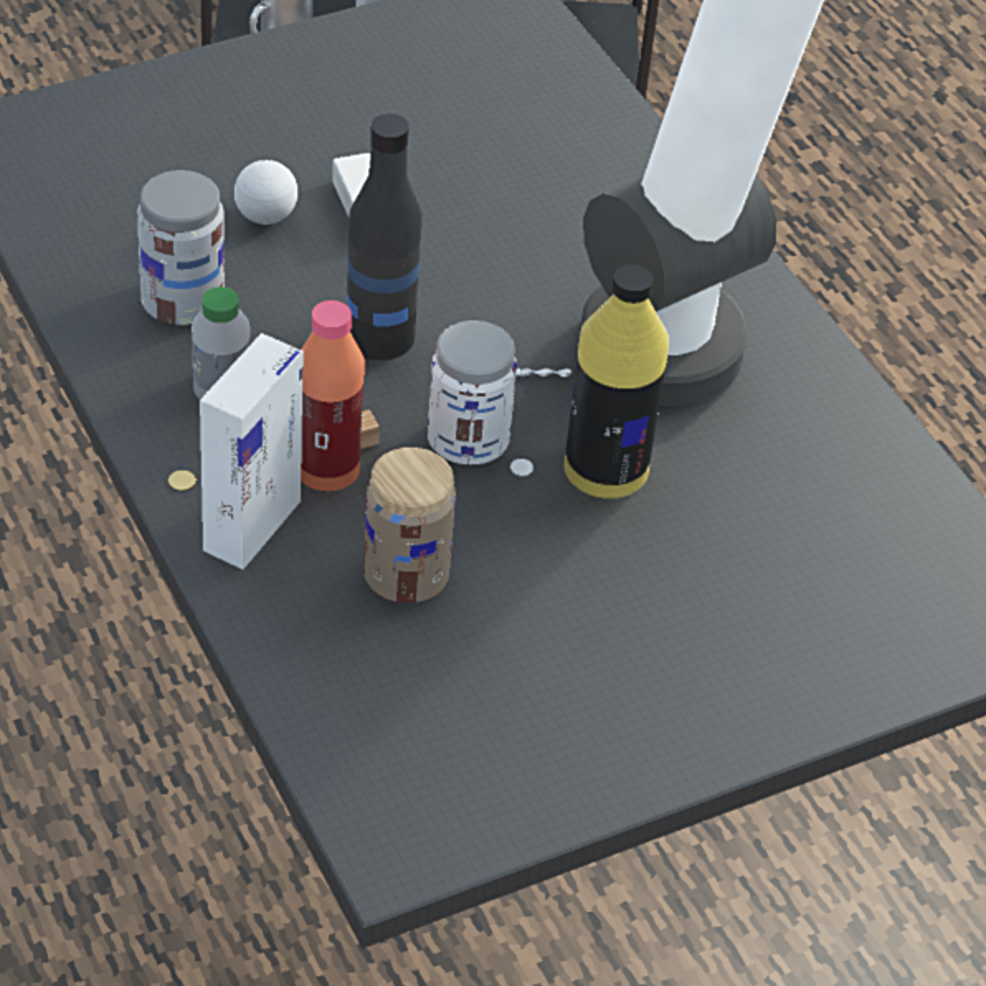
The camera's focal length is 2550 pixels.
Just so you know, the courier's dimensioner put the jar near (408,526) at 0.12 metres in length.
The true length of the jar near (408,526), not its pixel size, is 0.12 metres.
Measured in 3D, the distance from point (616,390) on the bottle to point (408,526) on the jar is 0.2 metres.
